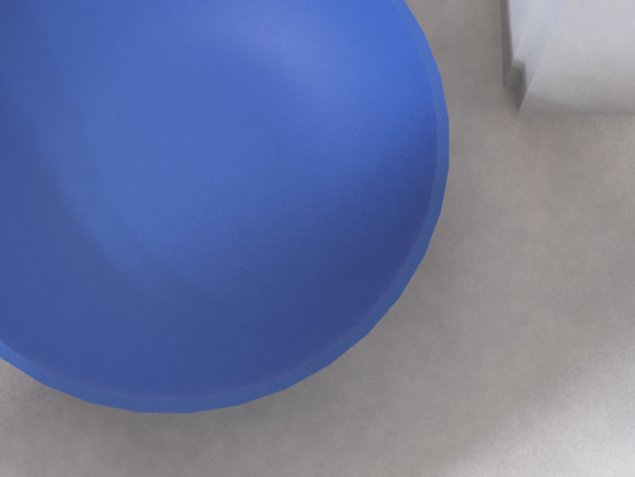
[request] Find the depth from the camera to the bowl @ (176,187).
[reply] 36.6 cm
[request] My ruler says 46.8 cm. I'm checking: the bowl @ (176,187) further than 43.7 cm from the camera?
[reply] yes
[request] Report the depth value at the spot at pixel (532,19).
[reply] 42 cm
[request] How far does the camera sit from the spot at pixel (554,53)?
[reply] 41.9 cm
